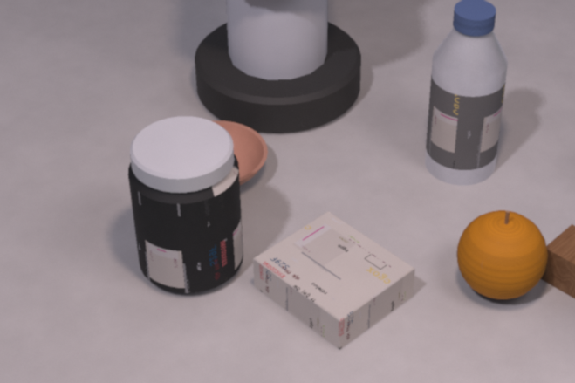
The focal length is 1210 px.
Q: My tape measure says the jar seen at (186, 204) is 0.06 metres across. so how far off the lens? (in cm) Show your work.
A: Physical size = 6.0 cm, as given
Endpoints: (133, 208), (240, 201)
Size in pixels = √((240 − 133)² + (208 − 201)²) = 107 px
Distance from the camera = focal length × physical size / size in pixels = 1210 × 6.0 / 107 = 67.9 cm
